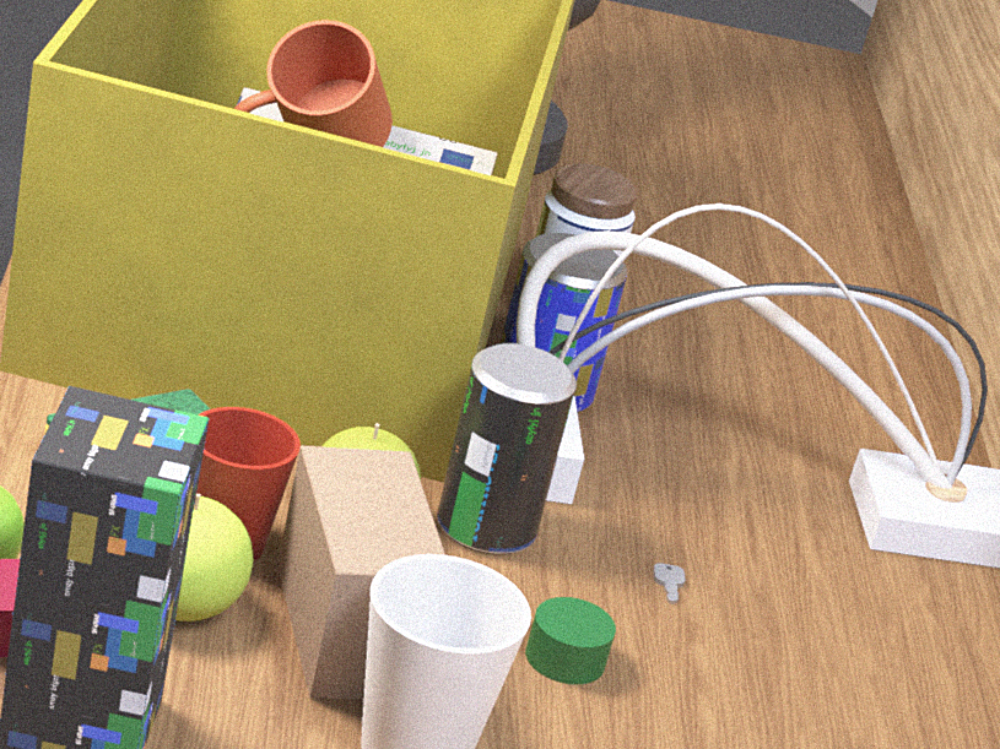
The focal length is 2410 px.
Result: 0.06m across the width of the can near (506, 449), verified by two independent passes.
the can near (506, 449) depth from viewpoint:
1.41m
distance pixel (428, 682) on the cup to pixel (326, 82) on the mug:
0.64m
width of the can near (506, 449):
0.06m
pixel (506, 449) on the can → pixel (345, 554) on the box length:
0.17m
